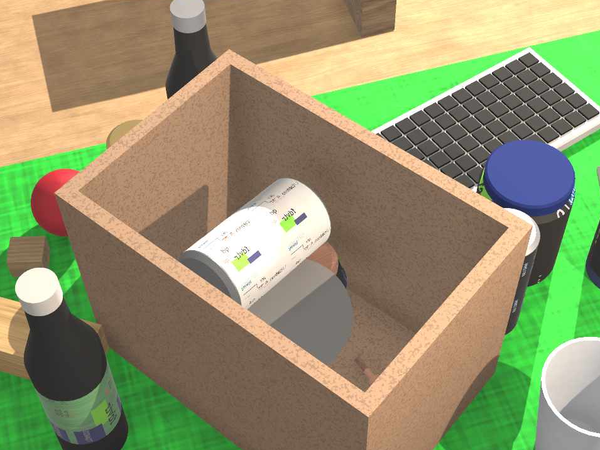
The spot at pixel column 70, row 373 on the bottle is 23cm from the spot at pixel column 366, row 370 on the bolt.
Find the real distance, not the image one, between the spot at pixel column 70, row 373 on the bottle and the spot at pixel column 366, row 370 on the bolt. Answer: 23cm.
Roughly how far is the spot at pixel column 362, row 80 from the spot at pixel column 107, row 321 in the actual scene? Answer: 132.4cm.
